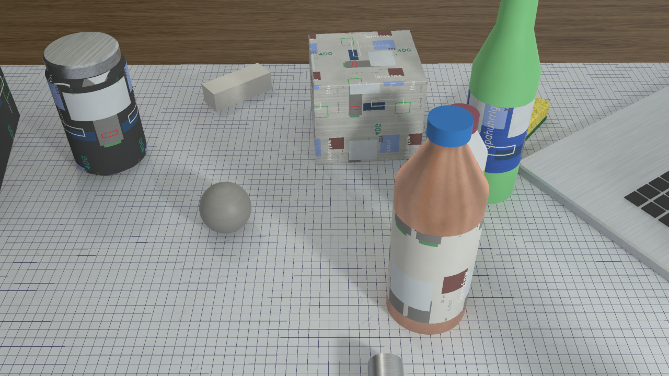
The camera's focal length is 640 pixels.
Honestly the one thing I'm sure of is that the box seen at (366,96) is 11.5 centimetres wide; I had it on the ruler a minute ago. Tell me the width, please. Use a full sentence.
The box seen at (366,96) has a width of 11.5 centimetres.

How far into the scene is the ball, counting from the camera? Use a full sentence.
The distance between the lens and the ball is 58 centimetres.

